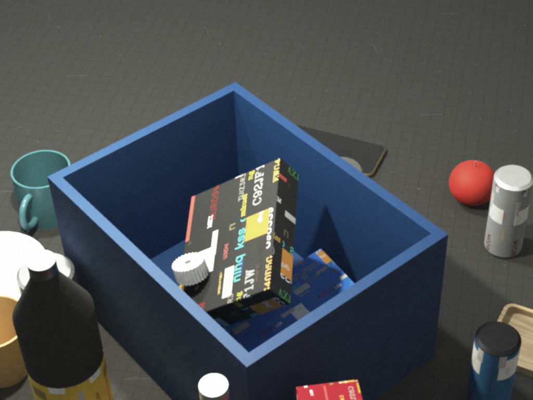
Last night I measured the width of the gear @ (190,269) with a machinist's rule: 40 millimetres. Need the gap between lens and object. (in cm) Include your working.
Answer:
True size: about 4.0 cm (from the question)
Edges: (174, 274), (206, 264)
Apparent size = sqrt((206 - 174)^2 + (274 - 264)^2) = 34 px
Focal length: about 1080 px
Depth = focal length * true size / apparent size = 1080 * 4.0 / 34 = 127.1 cm
